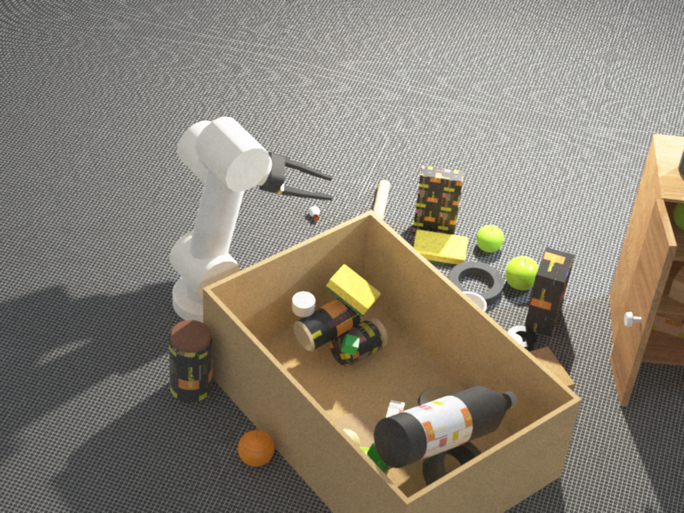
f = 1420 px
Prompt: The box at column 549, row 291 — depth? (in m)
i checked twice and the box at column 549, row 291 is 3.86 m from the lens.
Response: 3.86 m

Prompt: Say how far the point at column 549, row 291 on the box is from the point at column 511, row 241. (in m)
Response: 0.42 m

